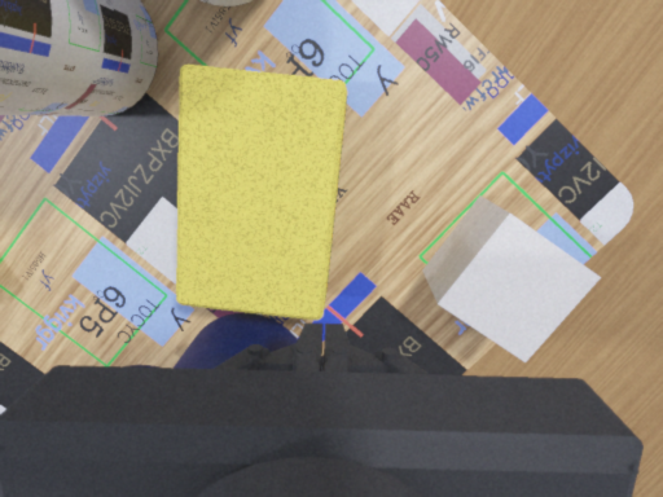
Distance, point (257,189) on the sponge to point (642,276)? 20.7 centimeters.
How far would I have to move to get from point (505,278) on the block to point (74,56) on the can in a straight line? 18.8 centimeters.
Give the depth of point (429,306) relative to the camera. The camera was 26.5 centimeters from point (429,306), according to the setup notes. 26.5 centimeters.
